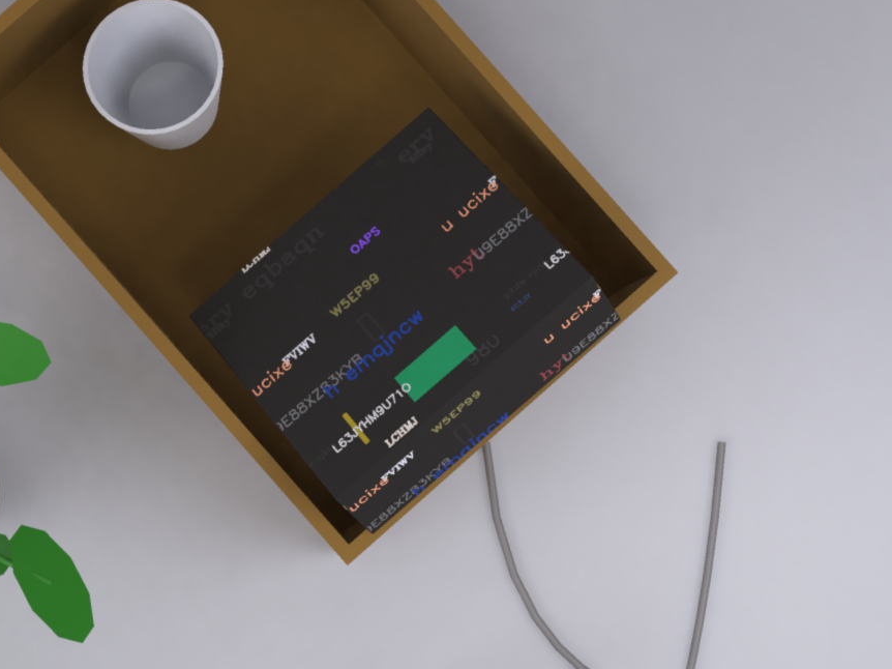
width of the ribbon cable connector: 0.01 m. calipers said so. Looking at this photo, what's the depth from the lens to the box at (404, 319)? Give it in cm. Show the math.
Physical span ≈ 19.2 cm
Edges: (277, 427), (528, 210)
Apparent span = √((528 - 277)² + (427 - 210)²) = 332 px
Focal length ≈ 2480 px
Depth = focal length × physical span / apparent span = 2480 × 19.2 / 332 = 143.4 cm
